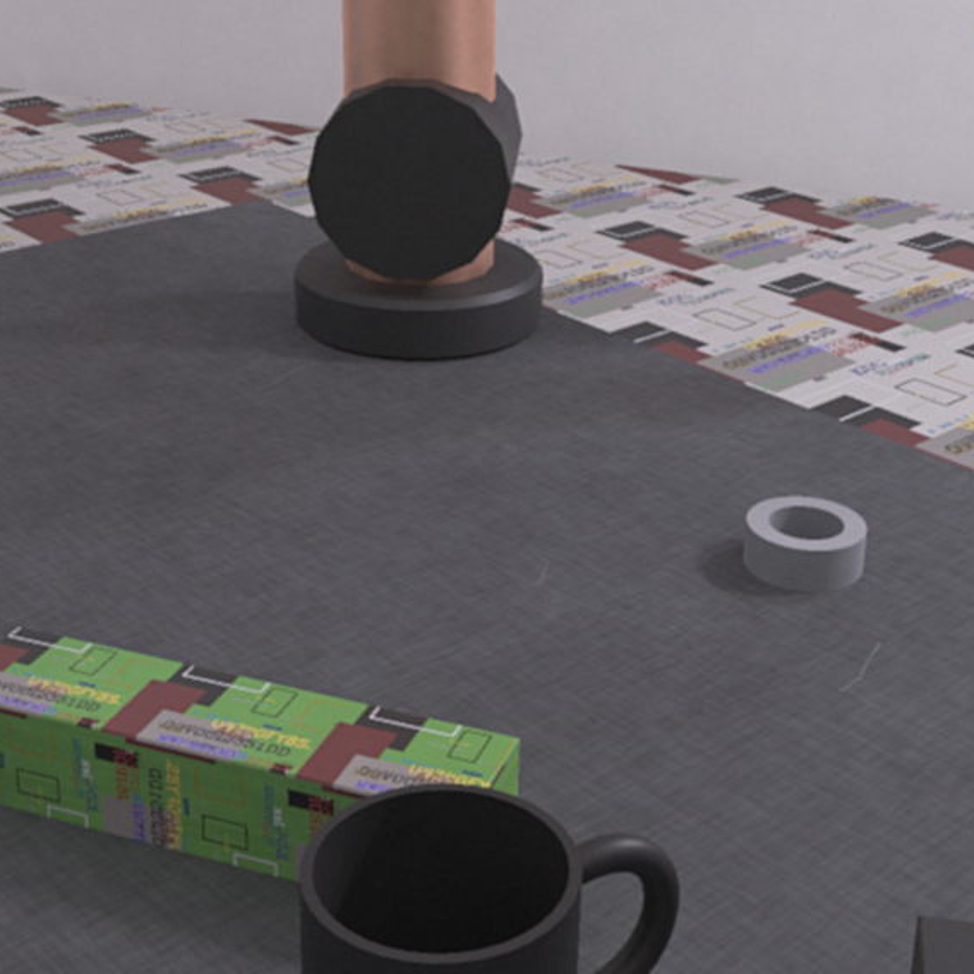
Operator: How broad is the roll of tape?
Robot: 4.9 centimeters
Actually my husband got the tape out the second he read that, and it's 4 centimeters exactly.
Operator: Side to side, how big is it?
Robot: 4 centimeters
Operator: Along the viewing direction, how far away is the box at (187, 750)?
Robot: 43.6 centimeters
